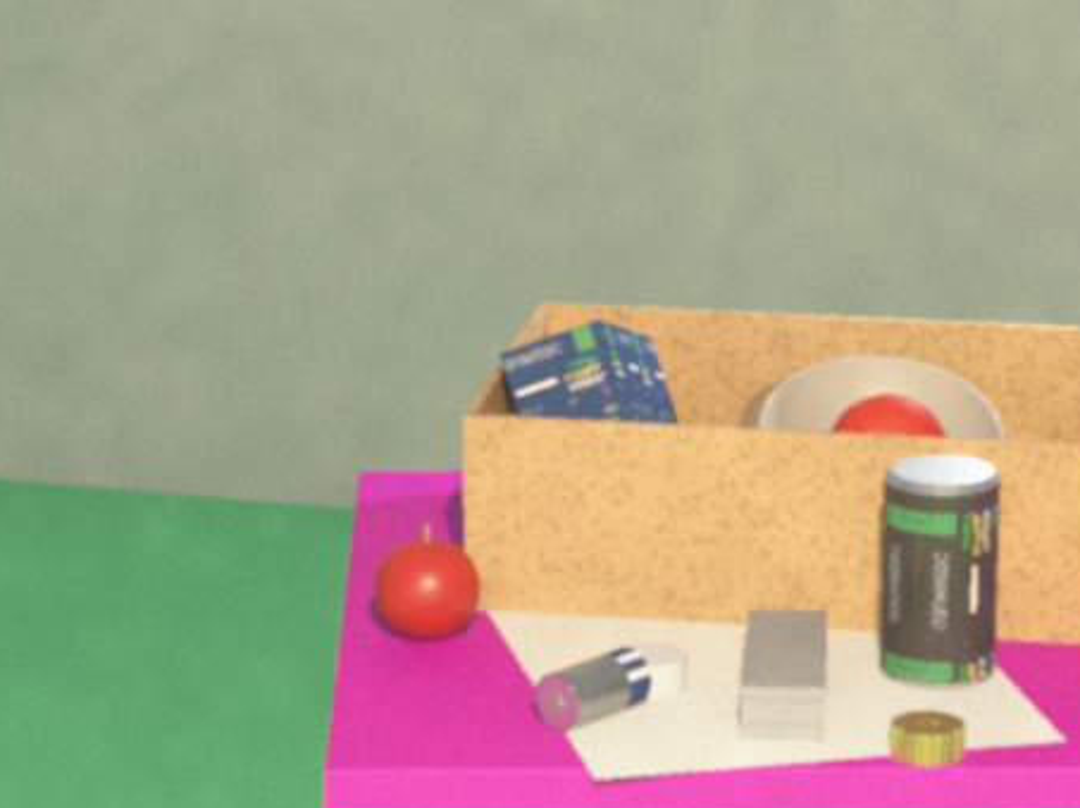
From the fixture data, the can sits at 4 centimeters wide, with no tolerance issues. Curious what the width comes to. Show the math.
Physical size ≈ 4.0 cm (given)
So the width is 4.0 cm.
